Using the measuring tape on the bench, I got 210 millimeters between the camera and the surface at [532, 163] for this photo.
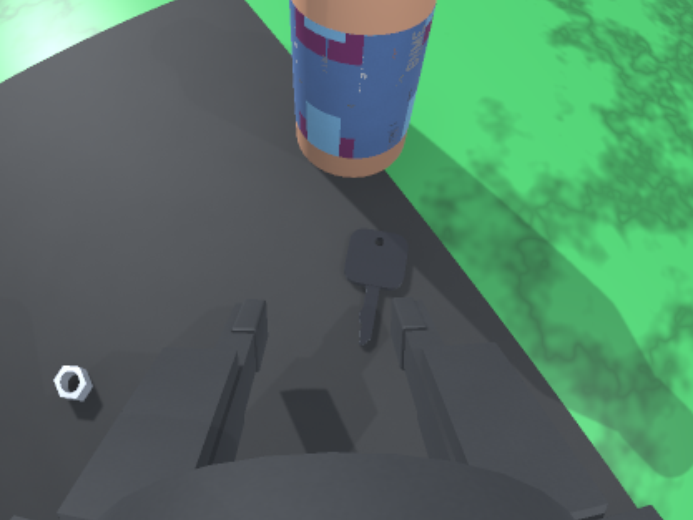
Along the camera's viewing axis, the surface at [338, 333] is 176 millimeters out.
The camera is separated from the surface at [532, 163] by 210 millimeters.
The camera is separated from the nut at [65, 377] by 160 millimeters.
